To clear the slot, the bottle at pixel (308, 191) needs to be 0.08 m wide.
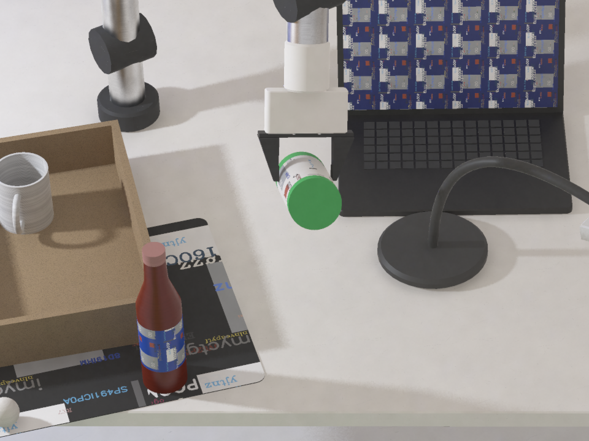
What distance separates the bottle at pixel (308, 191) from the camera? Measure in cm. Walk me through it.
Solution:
True span: about 6.7 cm
Endpoints: (284, 202), (331, 178)
Span in the image = sqrt((331 - 284)^2 + (202 - 178)^2) = 53 px
Focal length: about 2580 px
Distance from the camera = focal length * true span / span in the image = 2580 * 6.7 / 53 = 326.2 cm
